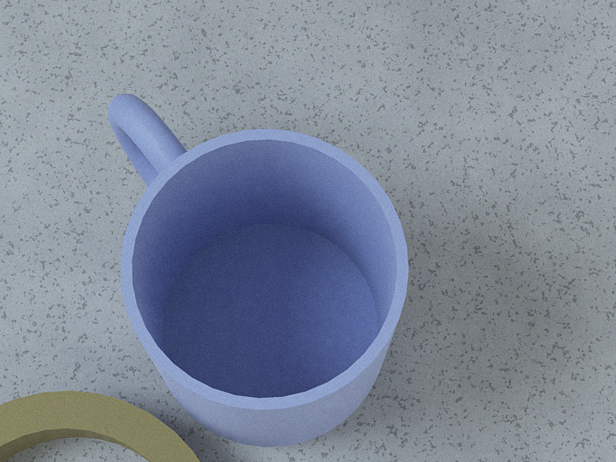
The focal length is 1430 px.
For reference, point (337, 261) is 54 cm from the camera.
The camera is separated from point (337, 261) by 54 cm.
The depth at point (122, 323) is 53.8 cm.
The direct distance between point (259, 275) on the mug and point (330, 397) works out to 11.4 cm.
